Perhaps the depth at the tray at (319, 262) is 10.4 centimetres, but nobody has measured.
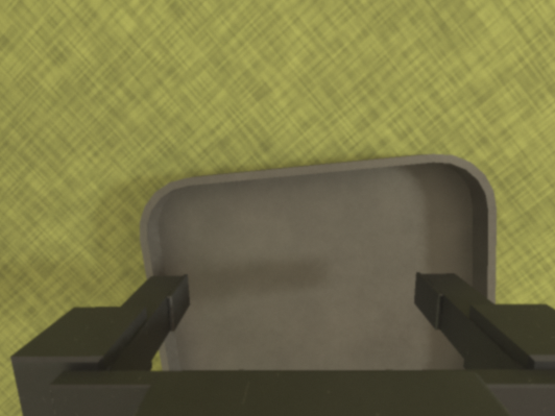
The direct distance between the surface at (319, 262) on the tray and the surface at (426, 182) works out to 6.7 centimetres.
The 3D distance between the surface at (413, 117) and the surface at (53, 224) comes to 19.8 centimetres.
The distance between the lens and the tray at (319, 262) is 17.6 centimetres.
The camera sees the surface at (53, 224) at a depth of 18.4 centimetres.
